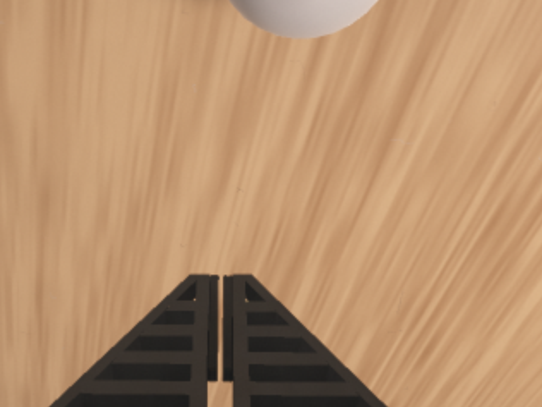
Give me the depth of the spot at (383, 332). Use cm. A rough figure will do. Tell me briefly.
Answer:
I'd say 37cm.
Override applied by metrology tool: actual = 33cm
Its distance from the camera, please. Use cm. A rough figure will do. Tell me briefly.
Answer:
According to the information above, 33cm.
